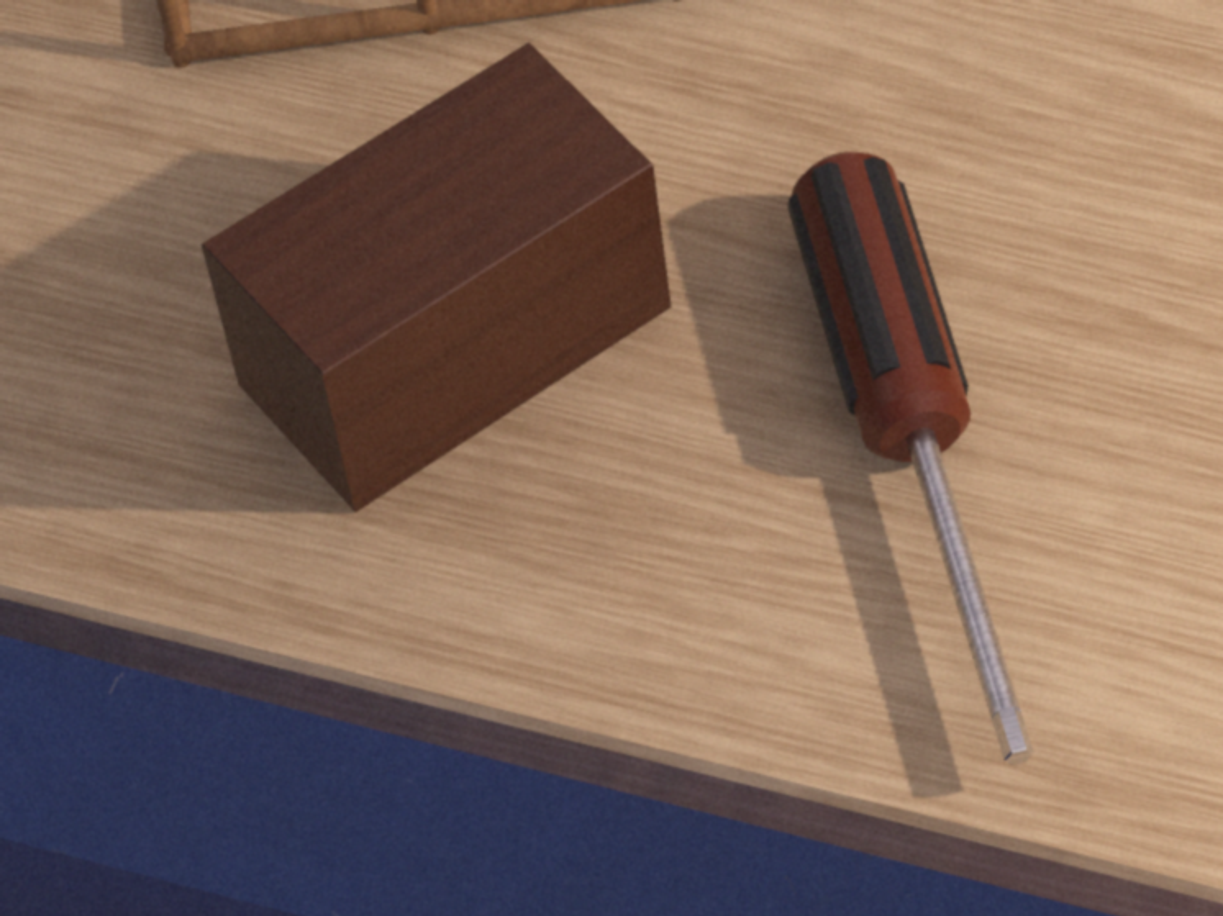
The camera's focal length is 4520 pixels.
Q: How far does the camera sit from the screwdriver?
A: 92.4 centimetres
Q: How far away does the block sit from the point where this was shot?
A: 90.6 centimetres
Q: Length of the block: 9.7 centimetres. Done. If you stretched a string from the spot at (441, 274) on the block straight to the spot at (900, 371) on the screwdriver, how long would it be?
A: 9.5 centimetres
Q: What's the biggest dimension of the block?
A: 9.7 centimetres
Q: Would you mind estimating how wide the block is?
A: 6.4 centimetres
